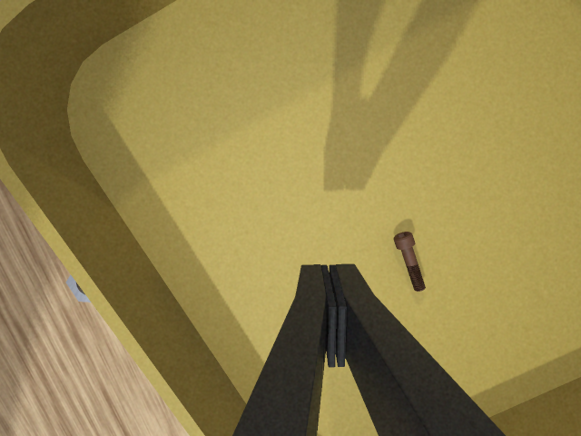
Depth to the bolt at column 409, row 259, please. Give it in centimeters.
About 15.7 centimetres from the camera.

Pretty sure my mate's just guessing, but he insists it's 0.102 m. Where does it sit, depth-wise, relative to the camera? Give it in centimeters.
15.7 centimetres.

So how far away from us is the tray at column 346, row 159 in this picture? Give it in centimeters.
Maybe 15.4 centimetres.

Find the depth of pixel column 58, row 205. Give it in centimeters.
Pixel column 58, row 205 sits about 12.6 centimetres away.

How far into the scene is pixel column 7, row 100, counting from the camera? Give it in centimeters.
Approximately 11.9 centimetres.

